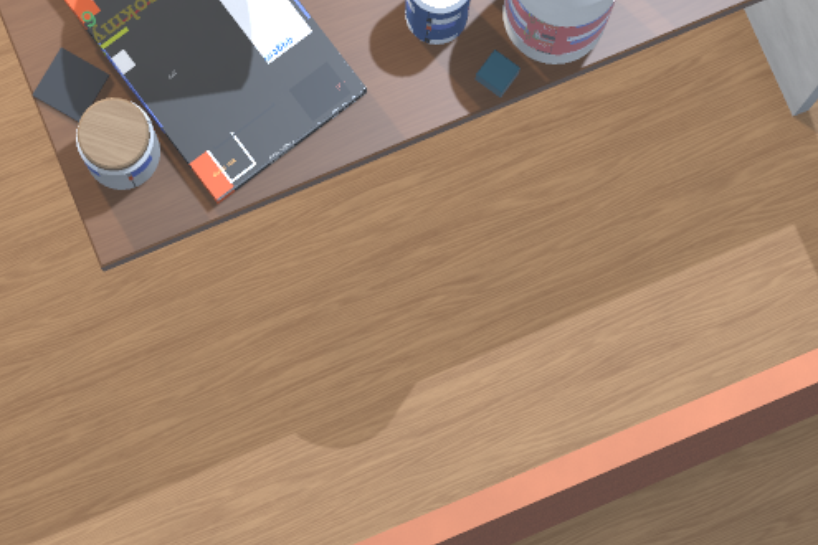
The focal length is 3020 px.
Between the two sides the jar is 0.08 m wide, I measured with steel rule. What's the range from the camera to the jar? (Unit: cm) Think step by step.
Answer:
True size ≈ 8.0 cm (your figure)
Edge pixels: (83, 157), (152, 130)
Size in the image = √((152 − 83)² + (157 − 130)²) = 74 px
Distance from the camera = focal length × true size / size in the image = 3020 × 8.0 / 74 = 326.5 cm
